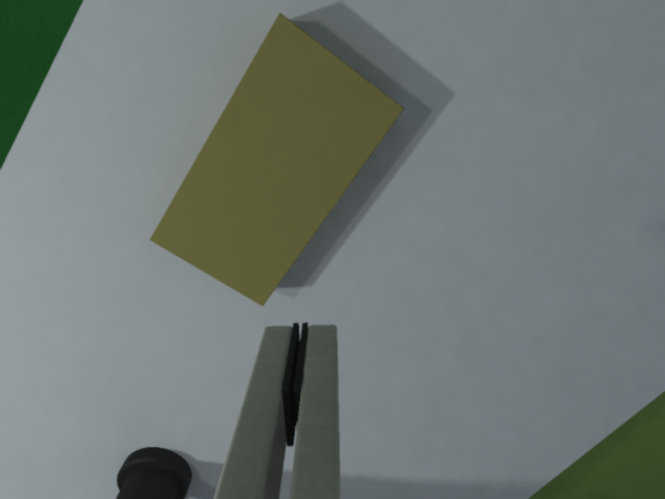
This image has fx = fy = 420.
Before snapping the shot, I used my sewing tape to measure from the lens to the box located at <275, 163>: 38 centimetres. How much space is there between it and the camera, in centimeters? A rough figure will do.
38
